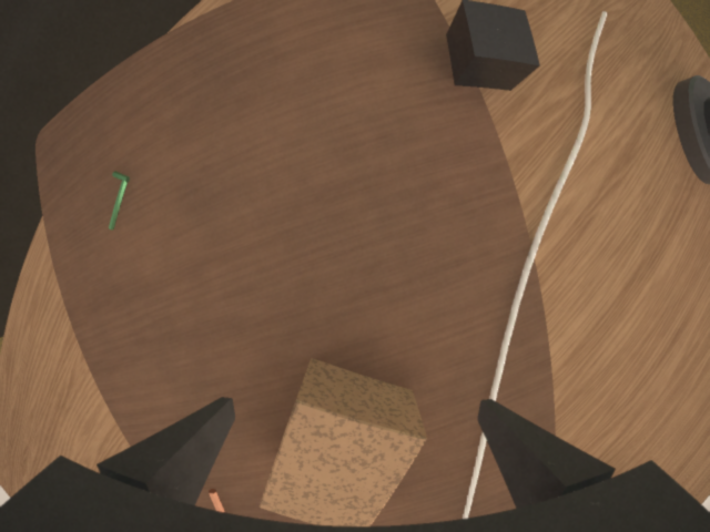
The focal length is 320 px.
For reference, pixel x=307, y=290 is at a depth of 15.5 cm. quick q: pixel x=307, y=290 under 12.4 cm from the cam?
no
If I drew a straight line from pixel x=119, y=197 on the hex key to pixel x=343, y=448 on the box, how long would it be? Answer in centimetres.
17.5
